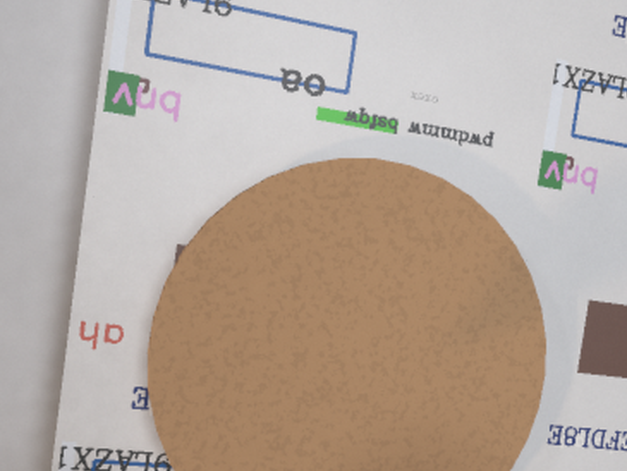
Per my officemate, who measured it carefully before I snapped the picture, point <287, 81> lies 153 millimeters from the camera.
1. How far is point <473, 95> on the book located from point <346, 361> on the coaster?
Straight line: 52 millimeters.
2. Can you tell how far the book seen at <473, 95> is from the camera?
That's 160 millimeters.
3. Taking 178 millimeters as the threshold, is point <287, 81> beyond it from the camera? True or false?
false
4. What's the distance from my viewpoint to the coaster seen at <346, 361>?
That's 153 millimeters.
